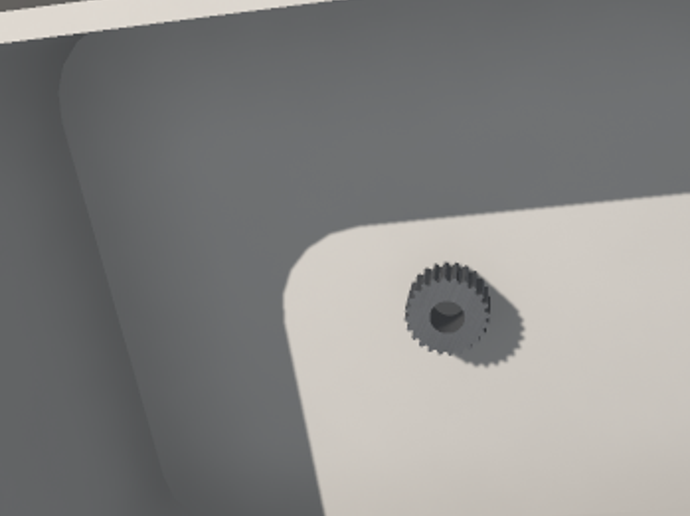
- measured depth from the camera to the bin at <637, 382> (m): 0.243
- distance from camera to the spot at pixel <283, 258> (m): 0.248
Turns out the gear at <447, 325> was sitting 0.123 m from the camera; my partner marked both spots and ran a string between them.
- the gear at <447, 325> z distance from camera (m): 0.123
